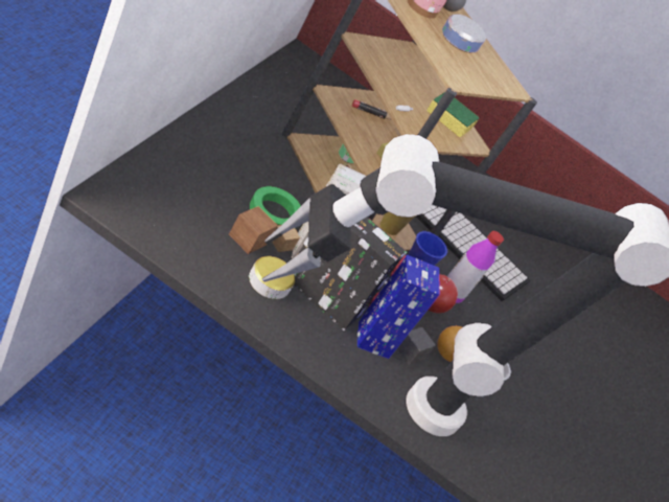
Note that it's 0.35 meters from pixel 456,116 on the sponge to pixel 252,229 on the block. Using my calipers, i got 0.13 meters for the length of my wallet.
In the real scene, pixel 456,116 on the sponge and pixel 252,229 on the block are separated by 0.35 meters, point to point.
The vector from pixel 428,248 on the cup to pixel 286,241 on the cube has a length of 0.26 meters.
